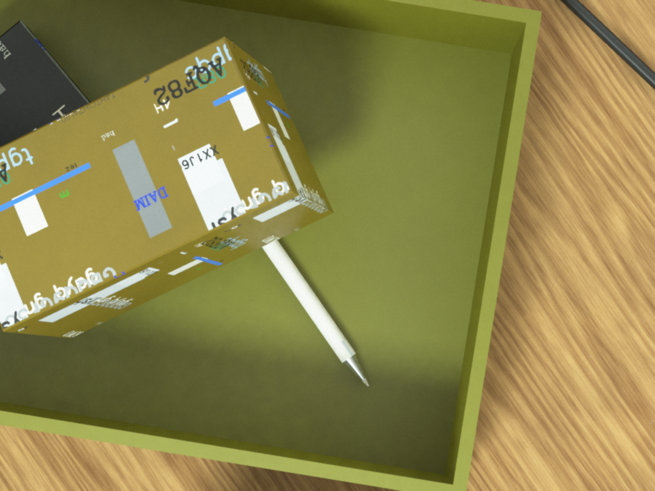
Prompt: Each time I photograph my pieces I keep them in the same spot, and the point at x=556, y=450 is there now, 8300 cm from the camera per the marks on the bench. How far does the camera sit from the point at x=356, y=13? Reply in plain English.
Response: It's about 76.9 cm away.

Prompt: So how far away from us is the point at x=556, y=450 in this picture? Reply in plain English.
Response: 8300 cm can't be right. It looks like about 79.2 cm.

